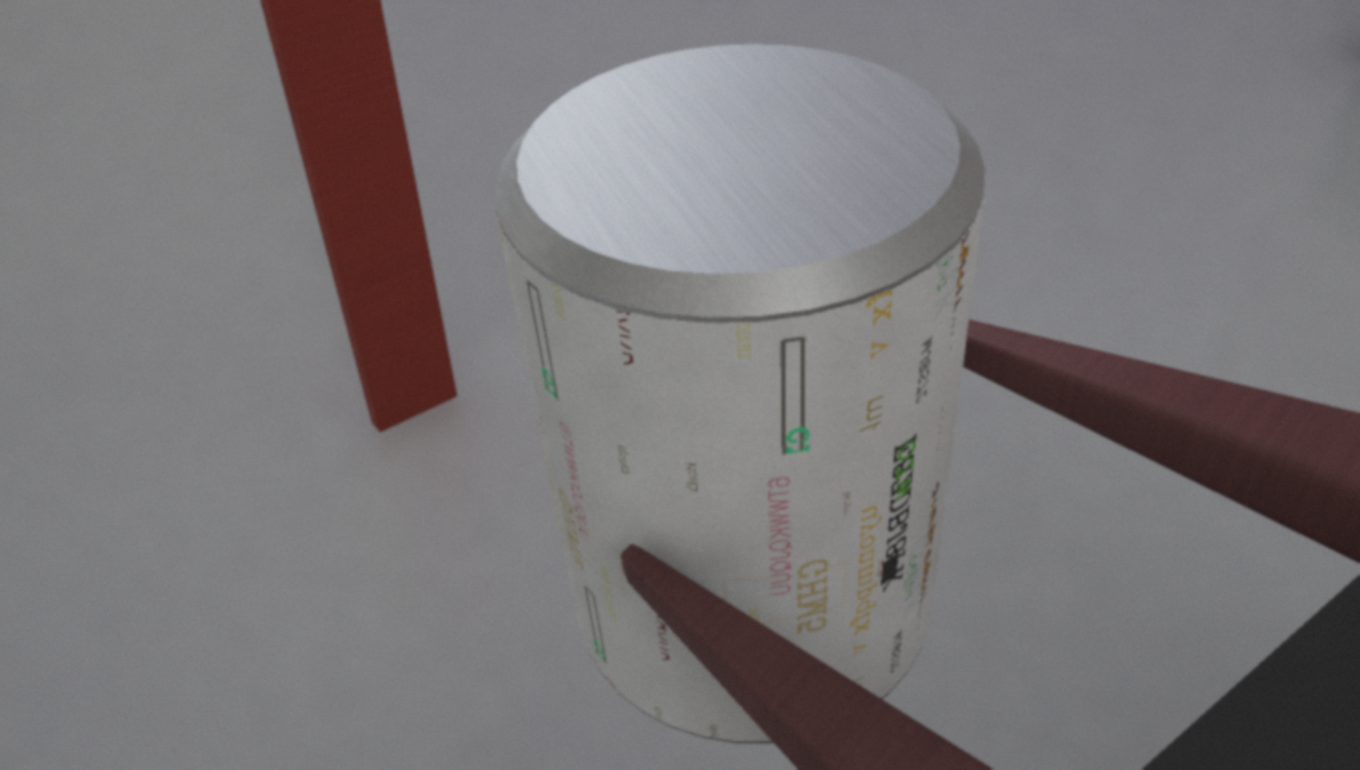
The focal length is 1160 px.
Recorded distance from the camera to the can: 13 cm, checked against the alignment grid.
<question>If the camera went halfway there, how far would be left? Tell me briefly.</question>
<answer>That would be 6.5 cm.</answer>
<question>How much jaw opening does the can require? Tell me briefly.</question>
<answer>5.8 cm</answer>
